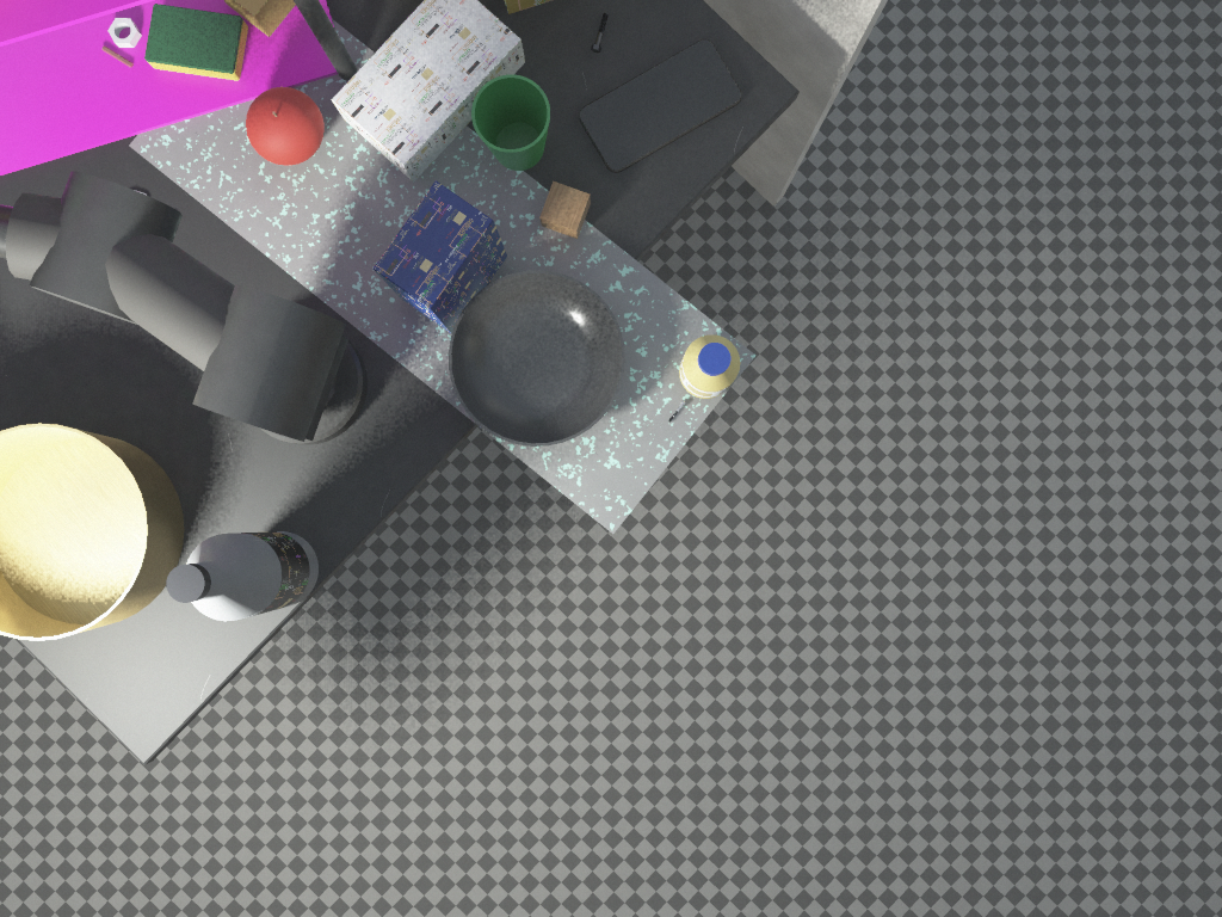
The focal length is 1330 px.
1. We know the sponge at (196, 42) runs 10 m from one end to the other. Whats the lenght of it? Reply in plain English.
Roughly 10 cm. The 10 m figure must have the wrong number or unit.
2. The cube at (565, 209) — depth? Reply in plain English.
Roughly 132 cm.
